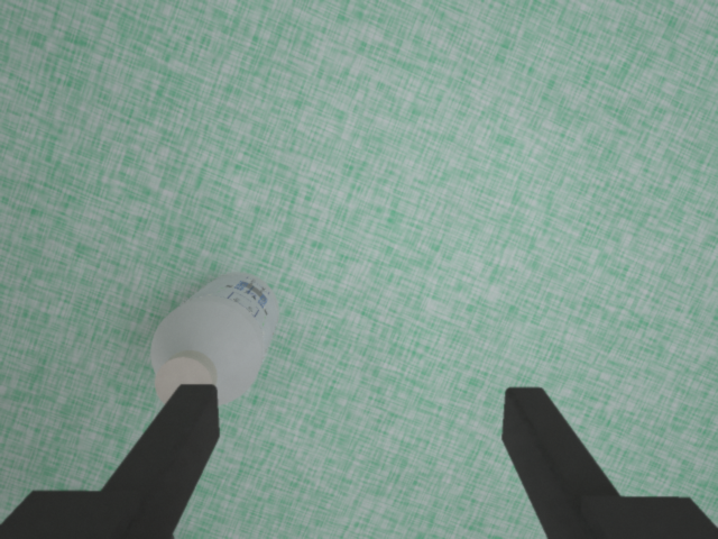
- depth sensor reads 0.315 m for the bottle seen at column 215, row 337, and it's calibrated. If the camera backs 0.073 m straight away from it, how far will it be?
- 0.388 m
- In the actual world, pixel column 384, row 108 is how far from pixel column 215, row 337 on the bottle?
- 0.236 m
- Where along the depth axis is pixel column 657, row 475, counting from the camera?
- 0.501 m
